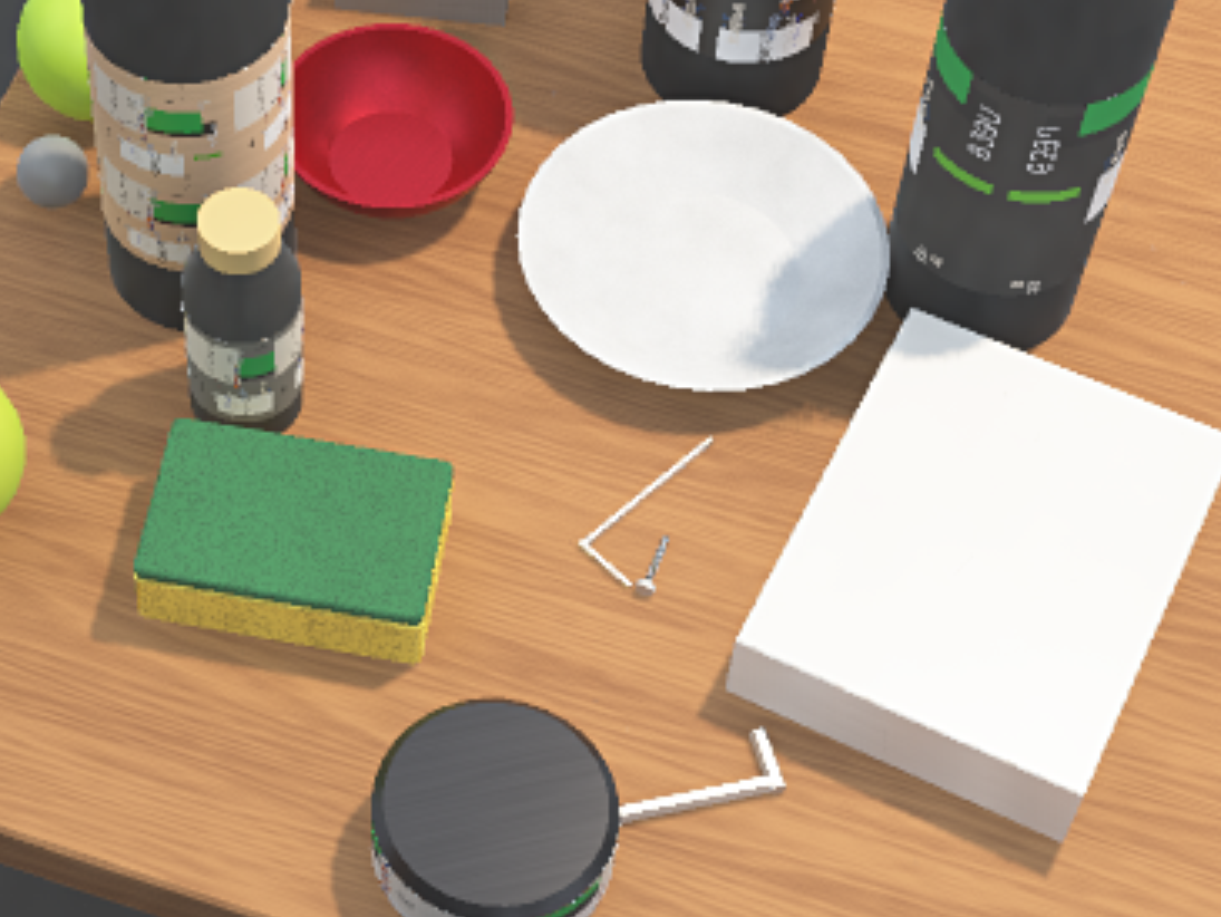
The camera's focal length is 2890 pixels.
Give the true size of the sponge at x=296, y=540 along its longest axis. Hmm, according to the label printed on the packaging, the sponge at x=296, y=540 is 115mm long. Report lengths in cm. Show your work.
True span = 11.5 cm (from the question)
Answer: 11.5 cm
